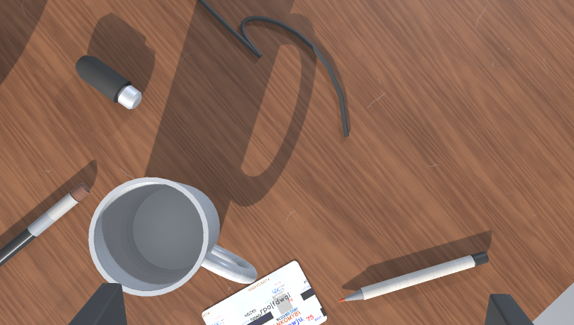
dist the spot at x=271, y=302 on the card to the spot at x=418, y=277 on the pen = 119mm
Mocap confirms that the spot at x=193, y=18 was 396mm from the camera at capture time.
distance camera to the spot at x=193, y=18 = 396mm
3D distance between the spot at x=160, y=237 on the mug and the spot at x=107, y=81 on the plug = 127mm
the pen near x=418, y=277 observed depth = 381mm
